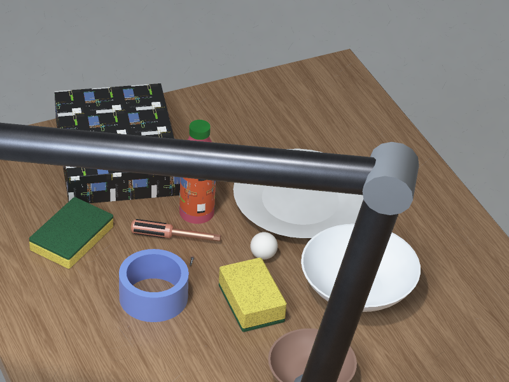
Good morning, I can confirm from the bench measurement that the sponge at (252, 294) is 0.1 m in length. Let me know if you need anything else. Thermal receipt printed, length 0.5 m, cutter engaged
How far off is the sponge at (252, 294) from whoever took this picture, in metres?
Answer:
2 m
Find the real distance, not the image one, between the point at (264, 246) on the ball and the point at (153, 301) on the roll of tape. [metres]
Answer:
0.2 m
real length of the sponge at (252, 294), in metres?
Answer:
0.1 m
